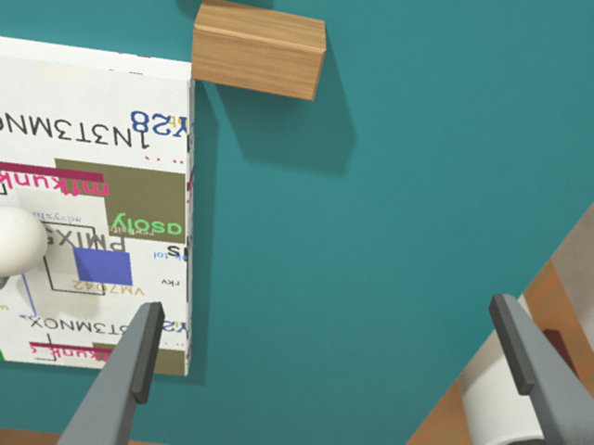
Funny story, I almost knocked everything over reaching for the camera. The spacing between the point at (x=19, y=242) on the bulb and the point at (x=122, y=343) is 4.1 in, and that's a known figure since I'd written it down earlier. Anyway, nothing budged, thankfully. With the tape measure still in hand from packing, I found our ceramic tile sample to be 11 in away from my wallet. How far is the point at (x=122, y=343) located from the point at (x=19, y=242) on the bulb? I get 4.1 in.
